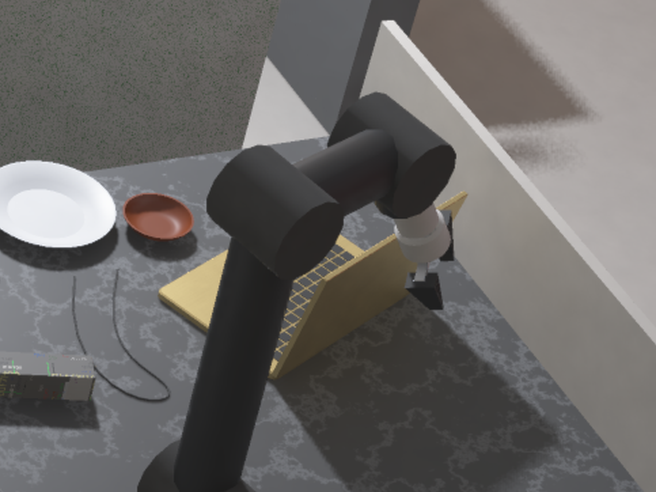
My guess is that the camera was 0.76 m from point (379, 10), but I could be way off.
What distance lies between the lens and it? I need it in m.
Approx. 5.54 m.
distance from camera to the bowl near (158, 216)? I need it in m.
Approx. 3.83 m.
